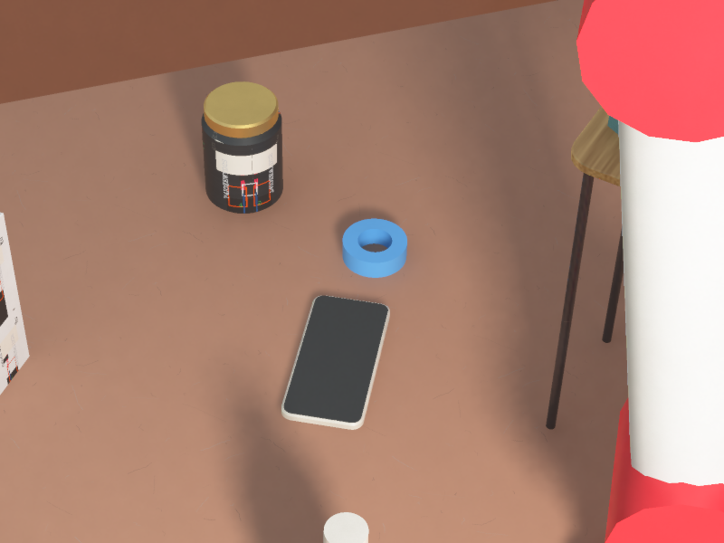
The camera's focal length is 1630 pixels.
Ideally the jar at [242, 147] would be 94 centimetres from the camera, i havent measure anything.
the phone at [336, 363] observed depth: 141.4 centimetres
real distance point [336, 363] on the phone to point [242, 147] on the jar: 22.8 centimetres
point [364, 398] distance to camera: 138.6 centimetres
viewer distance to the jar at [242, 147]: 149.8 centimetres
